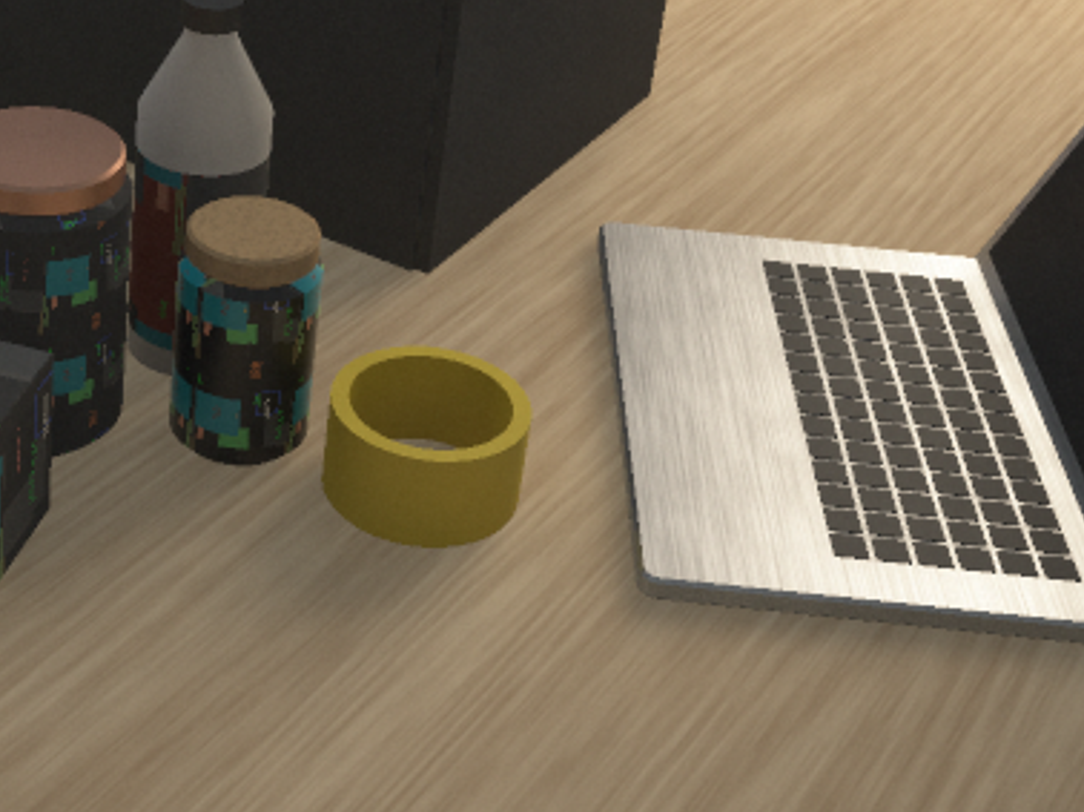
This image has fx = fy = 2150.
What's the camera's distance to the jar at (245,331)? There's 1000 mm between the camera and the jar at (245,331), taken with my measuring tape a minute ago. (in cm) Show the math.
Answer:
Depth ≈ 100.0 cm, as given
There's nothing to calculate: the depth is 100.0 cm.
